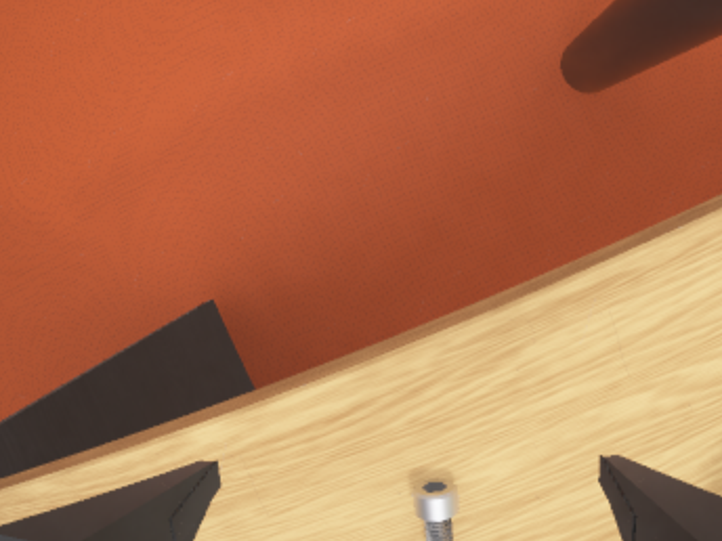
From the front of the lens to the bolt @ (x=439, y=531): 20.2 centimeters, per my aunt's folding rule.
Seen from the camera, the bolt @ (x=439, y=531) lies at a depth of 20.2 centimeters.
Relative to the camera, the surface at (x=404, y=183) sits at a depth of 77.5 centimeters.
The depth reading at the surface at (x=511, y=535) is 21.1 centimeters.
